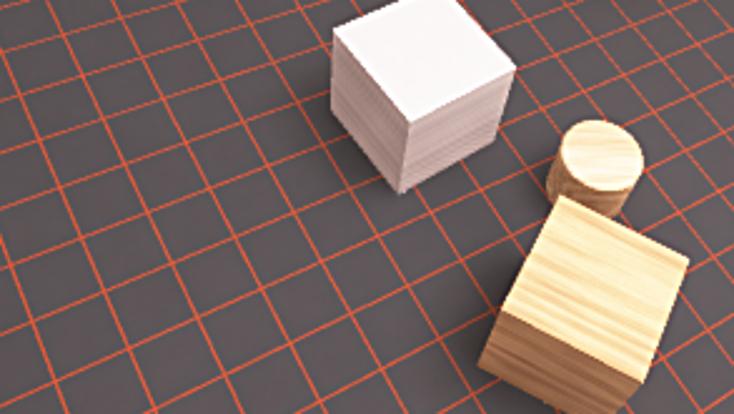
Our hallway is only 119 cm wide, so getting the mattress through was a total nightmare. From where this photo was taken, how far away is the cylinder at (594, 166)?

Around 26 cm.

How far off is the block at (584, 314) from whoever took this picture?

I'd say 21.6 cm.

